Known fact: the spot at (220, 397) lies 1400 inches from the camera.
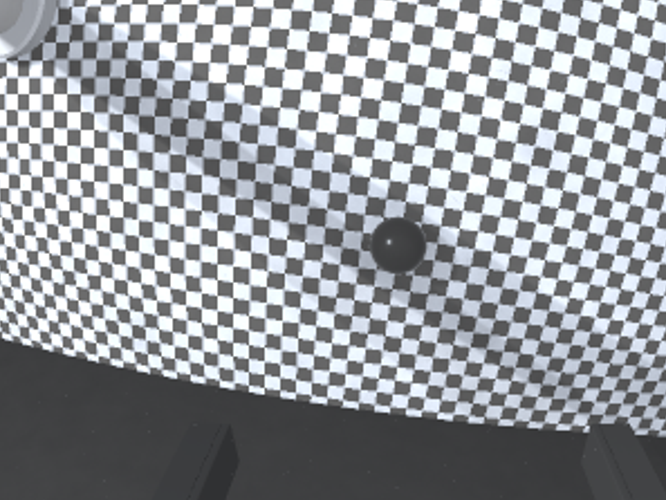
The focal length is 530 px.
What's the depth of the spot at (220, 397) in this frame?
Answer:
I think there's been a mix-up: it looks like 38.5 inches, not 1400 inches.
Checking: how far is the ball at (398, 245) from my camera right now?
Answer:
13.6 inches.
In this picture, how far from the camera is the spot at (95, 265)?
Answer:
16.9 inches.
